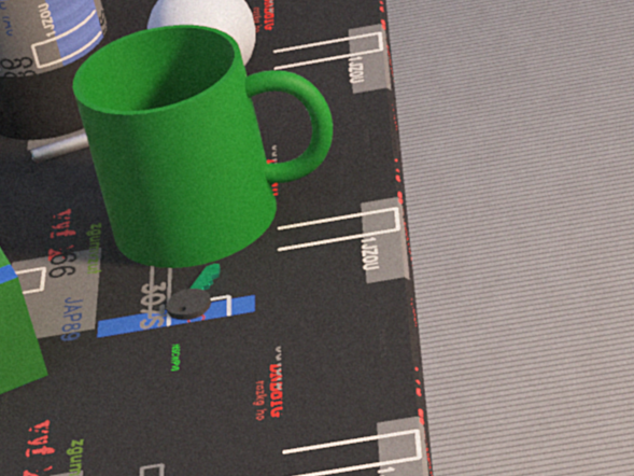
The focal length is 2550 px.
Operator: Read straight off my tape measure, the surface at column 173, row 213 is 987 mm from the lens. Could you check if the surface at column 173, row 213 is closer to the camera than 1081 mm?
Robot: yes
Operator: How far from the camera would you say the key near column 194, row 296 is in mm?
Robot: 978
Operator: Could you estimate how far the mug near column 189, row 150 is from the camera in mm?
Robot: 973
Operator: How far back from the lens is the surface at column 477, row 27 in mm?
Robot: 2624
